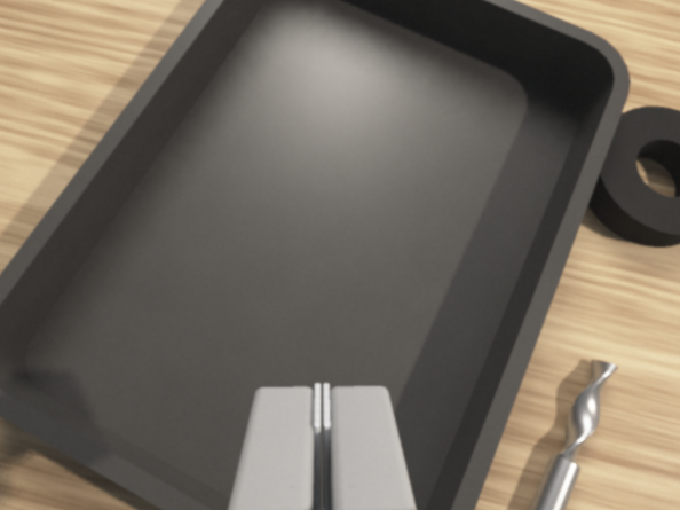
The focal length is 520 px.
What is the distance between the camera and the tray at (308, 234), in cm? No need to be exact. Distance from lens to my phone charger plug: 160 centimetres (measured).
Roughly 26 centimetres.
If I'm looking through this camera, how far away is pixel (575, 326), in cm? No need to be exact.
Somewhere near 25 centimetres.
